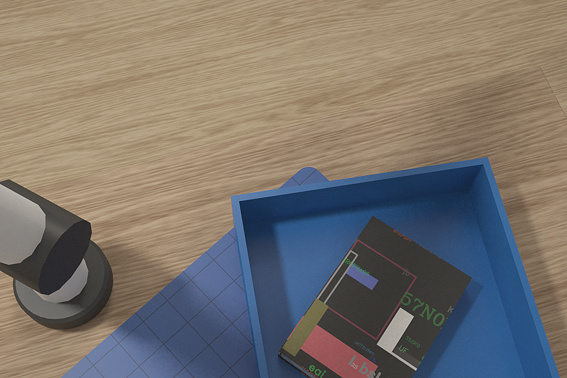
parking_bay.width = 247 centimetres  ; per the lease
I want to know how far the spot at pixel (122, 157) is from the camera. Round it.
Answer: roughly 181 centimetres
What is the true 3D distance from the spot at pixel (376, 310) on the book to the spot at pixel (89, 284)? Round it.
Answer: roughly 32 centimetres
